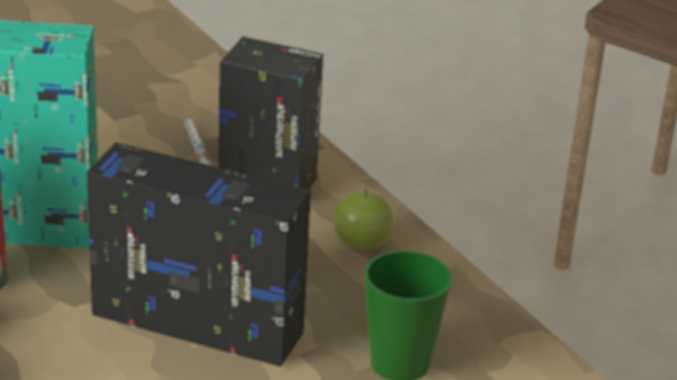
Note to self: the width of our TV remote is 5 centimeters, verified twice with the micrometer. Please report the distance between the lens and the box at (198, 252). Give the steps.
Real size ~ 20.6 cm
Endpoints: (90, 227), (305, 280)
Apparent size = sqrt((305 - 90)**2 + (280 - 227)**2) = 221 px
Focal length ~ 1810 px
Depth = focal length * real size / apparent size = 1810 * 20.6 / 221 = 168.7 cm
